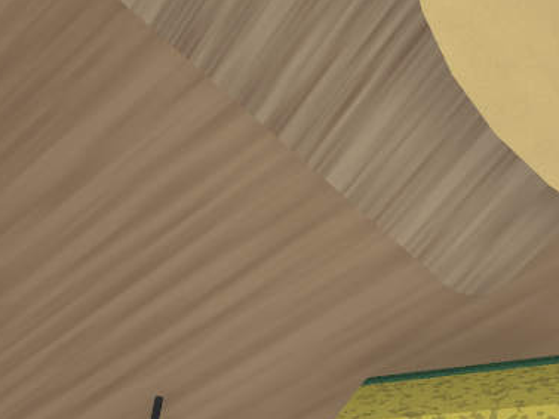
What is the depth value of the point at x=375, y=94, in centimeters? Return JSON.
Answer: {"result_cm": 19.1}
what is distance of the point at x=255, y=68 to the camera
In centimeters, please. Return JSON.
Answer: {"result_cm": 20.4}
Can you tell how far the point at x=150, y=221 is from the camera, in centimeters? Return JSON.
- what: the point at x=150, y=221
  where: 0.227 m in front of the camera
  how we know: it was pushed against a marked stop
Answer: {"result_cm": 22.7}
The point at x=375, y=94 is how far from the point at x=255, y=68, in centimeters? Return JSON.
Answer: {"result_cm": 3.8}
